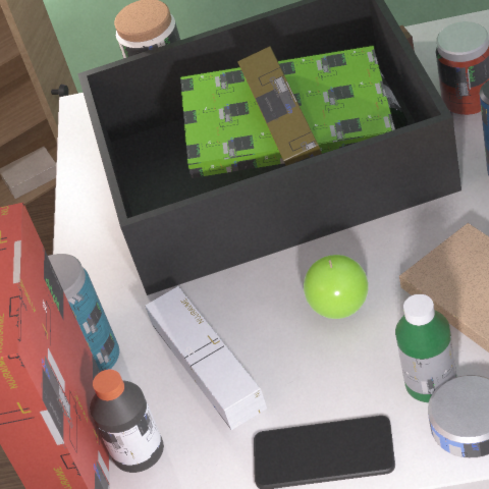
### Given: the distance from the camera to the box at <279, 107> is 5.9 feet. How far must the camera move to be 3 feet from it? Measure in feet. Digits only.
2.9

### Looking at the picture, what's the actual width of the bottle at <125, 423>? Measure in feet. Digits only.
0.2

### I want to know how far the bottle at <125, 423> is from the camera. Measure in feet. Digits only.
5.1

